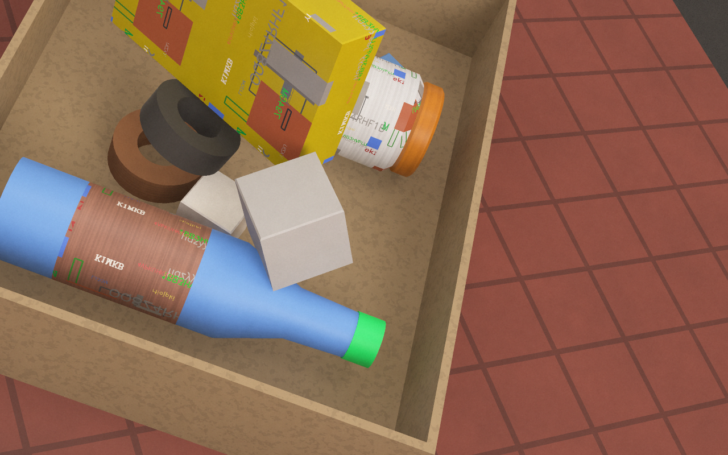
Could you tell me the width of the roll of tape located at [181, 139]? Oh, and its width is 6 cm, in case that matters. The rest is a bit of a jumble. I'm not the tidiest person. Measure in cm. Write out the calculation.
Actual size = 6.0 cm (given)
No estimate is needed, so the answer is 6.0 cm.
